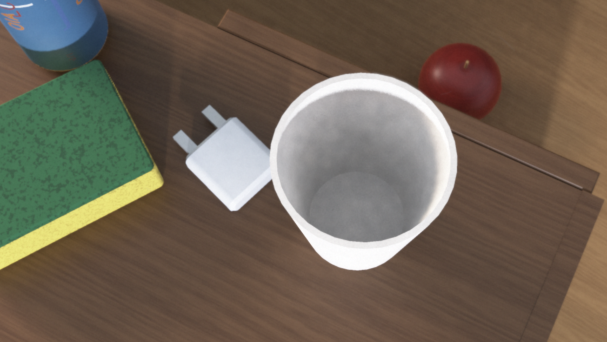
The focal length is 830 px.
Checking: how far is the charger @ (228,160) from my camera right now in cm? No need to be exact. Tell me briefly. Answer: Looks like 46 centimeters.
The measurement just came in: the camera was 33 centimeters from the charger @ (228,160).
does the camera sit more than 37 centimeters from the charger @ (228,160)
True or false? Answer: false
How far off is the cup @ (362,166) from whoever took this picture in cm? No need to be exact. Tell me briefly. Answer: The camera is 33 centimeters from the cup @ (362,166).
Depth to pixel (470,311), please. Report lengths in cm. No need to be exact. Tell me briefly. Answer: 32 centimeters.
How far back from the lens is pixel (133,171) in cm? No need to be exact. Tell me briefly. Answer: 32 centimeters.
